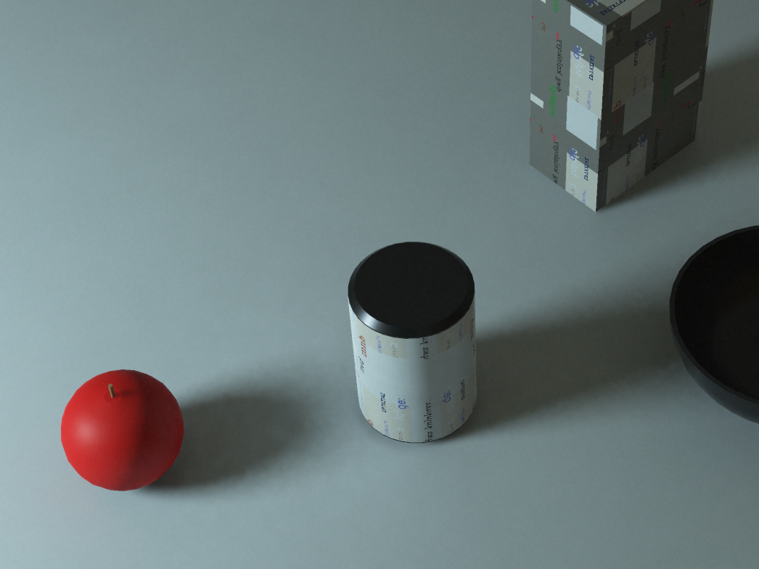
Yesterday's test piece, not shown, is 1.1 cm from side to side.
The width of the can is 7.2 cm.
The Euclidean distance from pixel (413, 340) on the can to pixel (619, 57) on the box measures 24.3 cm.
